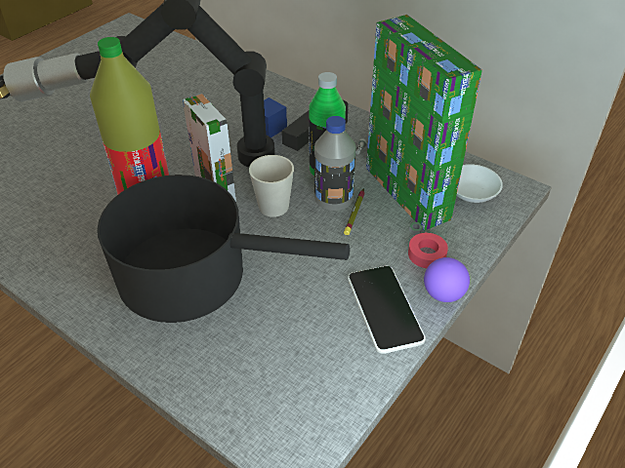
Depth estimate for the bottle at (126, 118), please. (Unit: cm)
Around 93.4 cm
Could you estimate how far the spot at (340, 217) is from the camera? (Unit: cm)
Around 109.6 cm
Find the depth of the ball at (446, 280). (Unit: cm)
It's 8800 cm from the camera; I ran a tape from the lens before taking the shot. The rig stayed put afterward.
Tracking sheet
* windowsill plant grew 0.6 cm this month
That 8800 cm doesn't fit this picture. I'd estimate 92.1 cm.
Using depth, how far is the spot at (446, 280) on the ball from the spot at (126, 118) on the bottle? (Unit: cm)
Around 51.4 cm
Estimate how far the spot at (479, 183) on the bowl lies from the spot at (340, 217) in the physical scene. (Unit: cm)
Around 26.2 cm
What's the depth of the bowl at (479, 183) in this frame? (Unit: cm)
Around 115.2 cm
